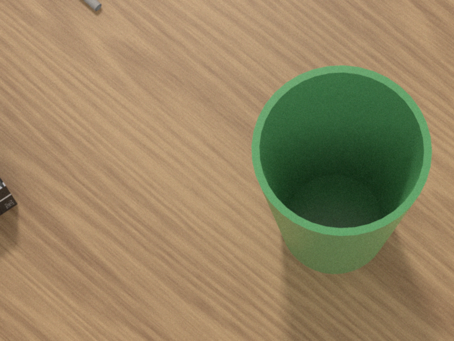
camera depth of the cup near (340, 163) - 59.2 cm
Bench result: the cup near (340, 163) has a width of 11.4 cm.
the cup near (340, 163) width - 11.4 cm
